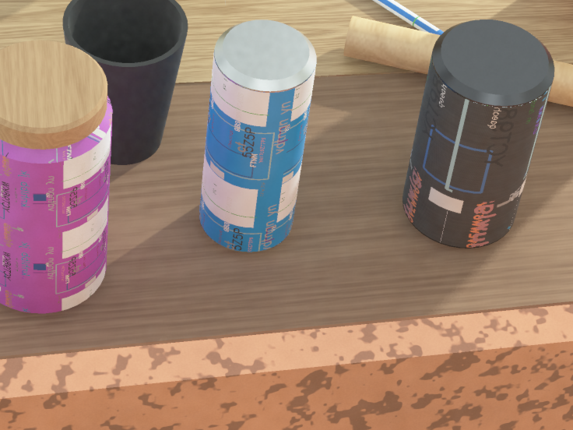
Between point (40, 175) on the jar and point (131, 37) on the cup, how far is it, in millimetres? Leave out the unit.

183

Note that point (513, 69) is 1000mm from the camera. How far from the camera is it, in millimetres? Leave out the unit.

1000

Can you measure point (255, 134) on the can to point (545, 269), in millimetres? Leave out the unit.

195

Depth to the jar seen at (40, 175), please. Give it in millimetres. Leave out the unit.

930

